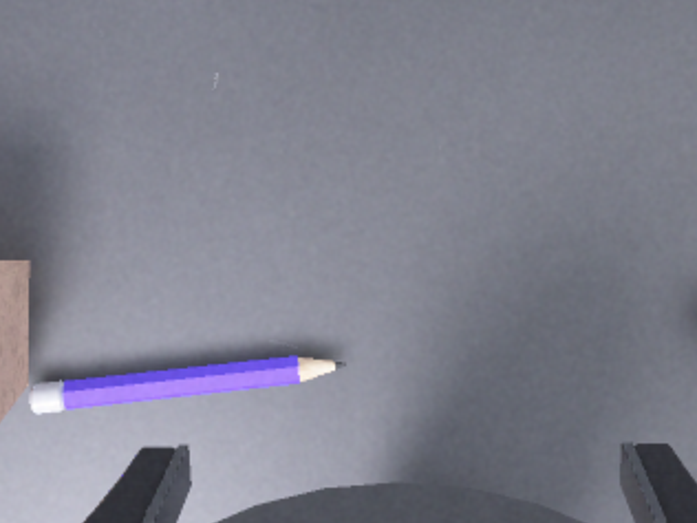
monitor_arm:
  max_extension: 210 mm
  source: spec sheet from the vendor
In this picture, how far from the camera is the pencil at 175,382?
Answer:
280 mm
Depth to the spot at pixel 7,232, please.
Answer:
275 mm
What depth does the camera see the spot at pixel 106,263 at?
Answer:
279 mm
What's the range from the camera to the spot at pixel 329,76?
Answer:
275 mm
